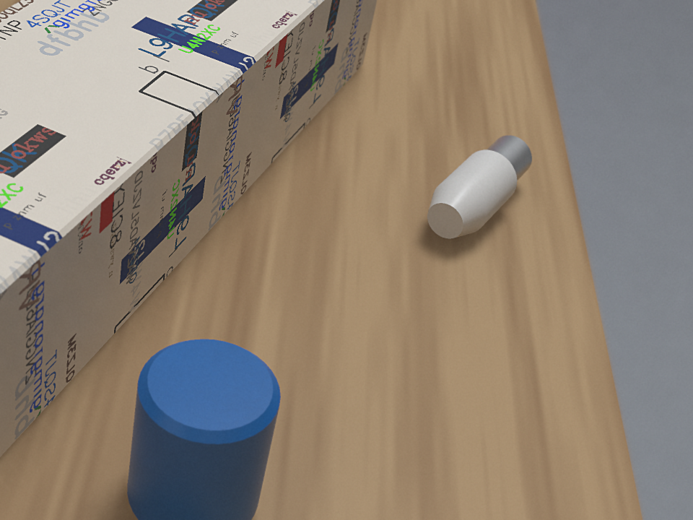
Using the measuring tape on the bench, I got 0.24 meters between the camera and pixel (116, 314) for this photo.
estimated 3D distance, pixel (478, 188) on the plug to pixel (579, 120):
2.31 meters
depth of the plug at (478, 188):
0.29 meters
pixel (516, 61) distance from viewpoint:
0.37 meters
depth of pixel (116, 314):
0.24 meters
